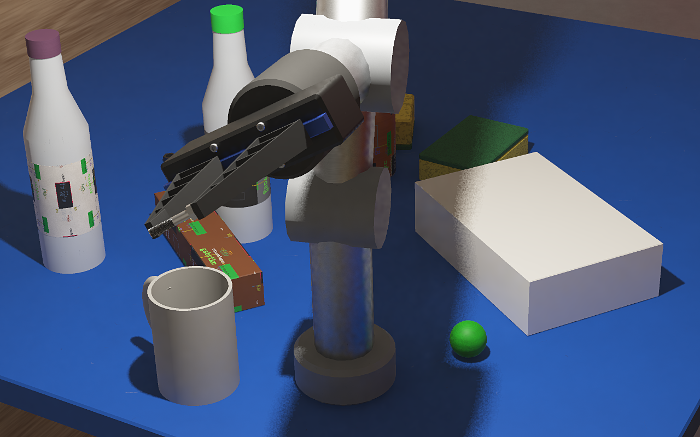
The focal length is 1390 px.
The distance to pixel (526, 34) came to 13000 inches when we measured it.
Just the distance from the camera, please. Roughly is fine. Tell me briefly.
13000 inches can't be right. It looks like about 72 inches.
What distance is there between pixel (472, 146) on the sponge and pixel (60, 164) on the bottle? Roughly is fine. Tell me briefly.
I'd say 17 inches.
